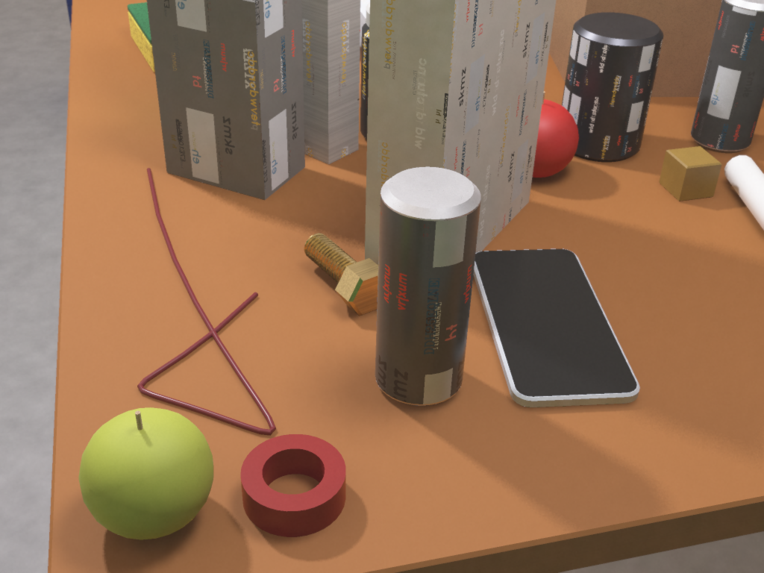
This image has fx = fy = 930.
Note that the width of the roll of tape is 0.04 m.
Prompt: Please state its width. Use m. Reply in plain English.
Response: 0.04 m wide.

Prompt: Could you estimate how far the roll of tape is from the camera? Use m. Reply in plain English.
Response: The camera is 0.35 m from the roll of tape.

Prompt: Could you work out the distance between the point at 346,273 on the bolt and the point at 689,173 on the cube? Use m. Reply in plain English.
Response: Straight line: 0.24 m.

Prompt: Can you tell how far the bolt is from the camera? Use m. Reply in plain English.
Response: It's 0.47 m away.

